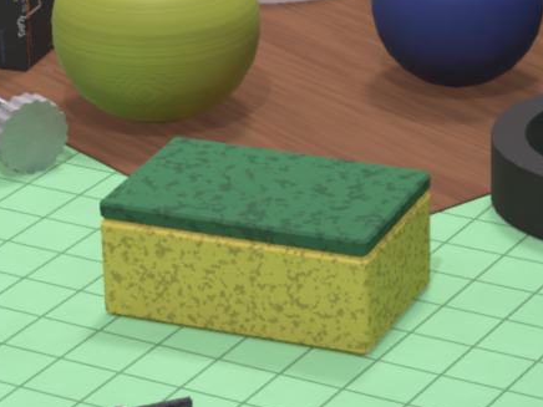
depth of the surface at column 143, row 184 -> Approx. 0.971 metres
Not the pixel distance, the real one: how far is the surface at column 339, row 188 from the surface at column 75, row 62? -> Approx. 0.174 metres
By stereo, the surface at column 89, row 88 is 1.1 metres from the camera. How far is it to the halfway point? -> 0.55 metres
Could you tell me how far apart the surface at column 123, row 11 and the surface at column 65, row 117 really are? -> Approx. 0.044 metres
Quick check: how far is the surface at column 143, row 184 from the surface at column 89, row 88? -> Approx. 0.142 metres
